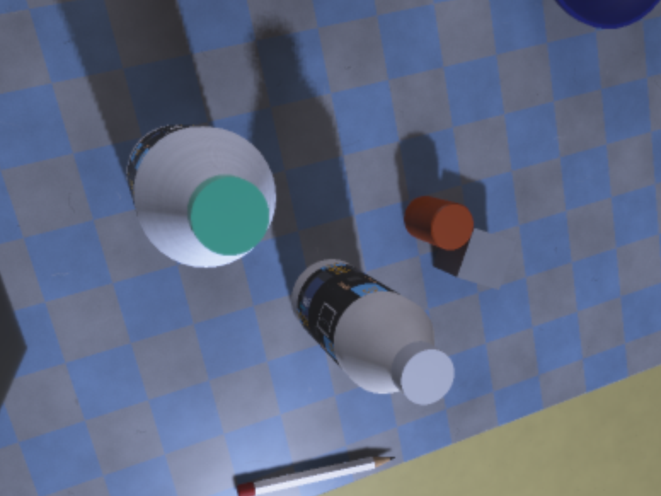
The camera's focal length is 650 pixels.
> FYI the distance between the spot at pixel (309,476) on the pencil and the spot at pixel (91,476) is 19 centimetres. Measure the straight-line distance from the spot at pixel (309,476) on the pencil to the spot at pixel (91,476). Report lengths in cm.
The stated value is 19 centimetres.
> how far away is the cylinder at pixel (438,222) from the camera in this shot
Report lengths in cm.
The depth is 53.3 centimetres.
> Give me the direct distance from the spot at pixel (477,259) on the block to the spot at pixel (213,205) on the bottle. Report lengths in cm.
33.1 centimetres
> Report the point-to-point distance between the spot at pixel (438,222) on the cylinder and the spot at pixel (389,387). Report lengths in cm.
I get 16.2 centimetres.
